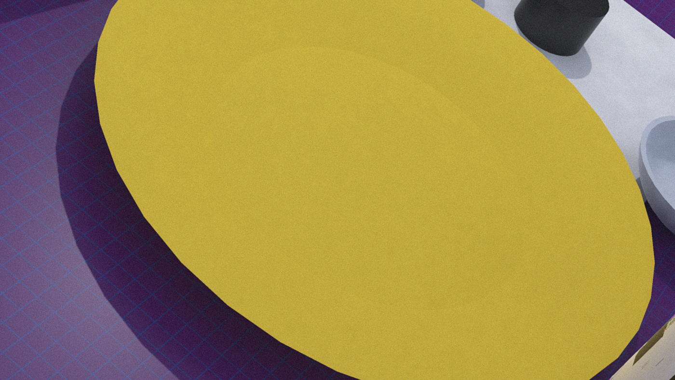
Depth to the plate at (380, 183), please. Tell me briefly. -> About 545 millimeters.
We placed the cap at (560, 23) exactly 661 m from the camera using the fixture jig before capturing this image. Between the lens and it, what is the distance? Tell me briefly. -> I think there's been a mix-up: it looks like 661 millimeters, not 661 m.
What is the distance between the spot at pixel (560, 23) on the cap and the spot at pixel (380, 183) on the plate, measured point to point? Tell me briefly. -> Around 173 millimeters, point to point.
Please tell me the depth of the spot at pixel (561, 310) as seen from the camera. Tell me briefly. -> 527 millimeters.
